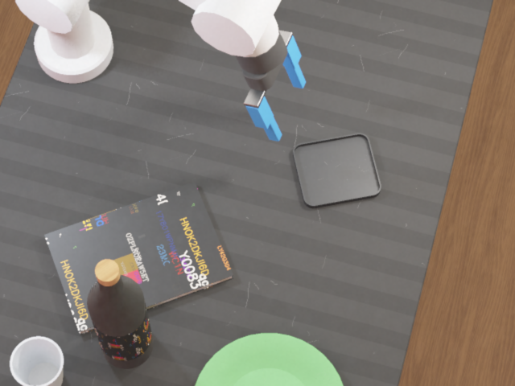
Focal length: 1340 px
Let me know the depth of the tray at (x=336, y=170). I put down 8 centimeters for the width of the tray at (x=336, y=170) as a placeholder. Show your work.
Actual size: about 12.3 cm
Edge pixels: (297, 177), (375, 163)
Size in pixels = sqrt((375 - 297)^2 + (177 - 163)^2) = 79 px
Distance from the camera = focal length * actual size / size in pixels = 1340 * 12.3 / 79 = 208.6 cm
